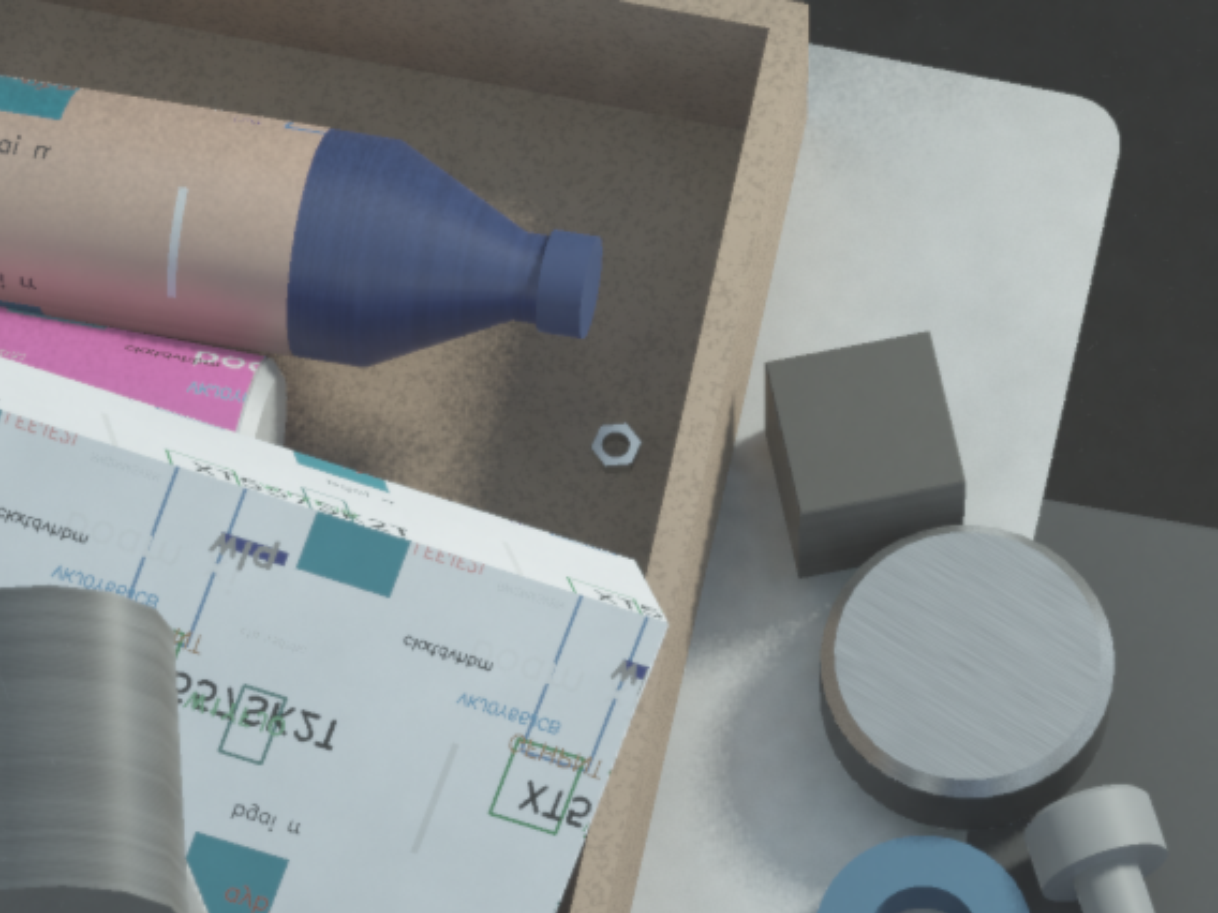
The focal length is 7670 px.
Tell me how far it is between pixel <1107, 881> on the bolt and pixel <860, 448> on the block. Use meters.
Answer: 0.15
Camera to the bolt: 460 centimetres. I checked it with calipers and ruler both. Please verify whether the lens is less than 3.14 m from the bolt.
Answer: no
